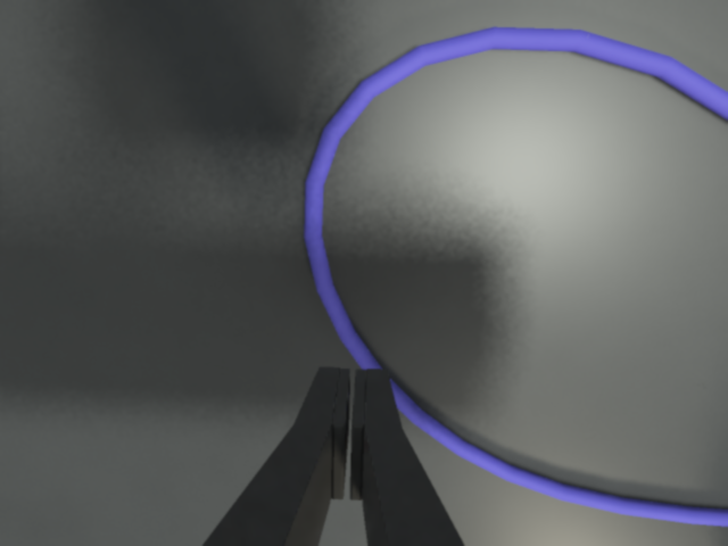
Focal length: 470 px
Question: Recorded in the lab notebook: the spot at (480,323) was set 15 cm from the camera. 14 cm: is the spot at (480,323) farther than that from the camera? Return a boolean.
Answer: True

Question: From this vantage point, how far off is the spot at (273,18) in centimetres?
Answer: 12.6 cm.

